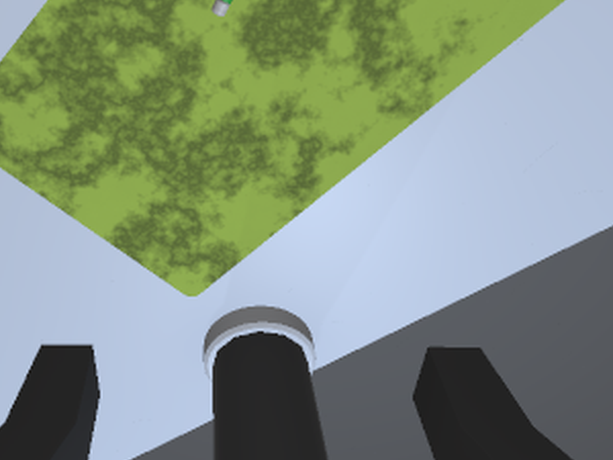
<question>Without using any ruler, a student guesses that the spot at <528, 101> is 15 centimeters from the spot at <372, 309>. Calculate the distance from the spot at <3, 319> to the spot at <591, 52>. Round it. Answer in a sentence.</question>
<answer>The direct distance between the spot at <3, 319> and the spot at <591, 52> works out to 45 centimeters.</answer>
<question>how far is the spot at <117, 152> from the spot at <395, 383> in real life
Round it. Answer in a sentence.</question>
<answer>A string stretched from the spot at <395, 383> to the spot at <117, 152> would measure 180 centimeters.</answer>
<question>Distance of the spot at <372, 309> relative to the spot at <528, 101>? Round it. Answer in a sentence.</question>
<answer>The Euclidean distance from the spot at <528, 101> to the spot at <372, 309> measures 19 centimeters.</answer>
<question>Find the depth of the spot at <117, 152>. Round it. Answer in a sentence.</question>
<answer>Along the camera's viewing axis, the spot at <117, 152> is 36 centimeters out.</answer>
